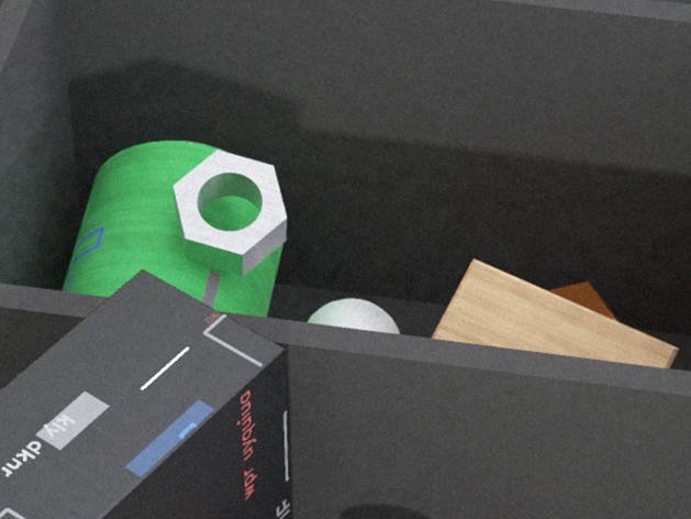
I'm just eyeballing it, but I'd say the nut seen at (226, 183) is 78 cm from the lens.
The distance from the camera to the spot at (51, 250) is 102.5 cm.
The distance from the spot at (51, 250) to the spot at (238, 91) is 10.2 cm.
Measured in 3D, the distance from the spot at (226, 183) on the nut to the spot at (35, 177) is 8.5 cm.
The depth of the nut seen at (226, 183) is 95.1 cm.
